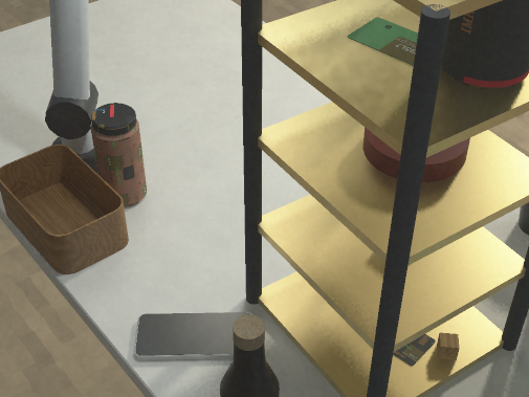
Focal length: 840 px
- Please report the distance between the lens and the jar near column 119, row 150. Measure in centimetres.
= 117.2
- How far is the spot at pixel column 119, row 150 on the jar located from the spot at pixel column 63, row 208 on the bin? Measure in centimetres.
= 14.2
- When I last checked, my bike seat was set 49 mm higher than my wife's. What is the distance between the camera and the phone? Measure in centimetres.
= 105.8
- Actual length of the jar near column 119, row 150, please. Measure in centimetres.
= 15.4
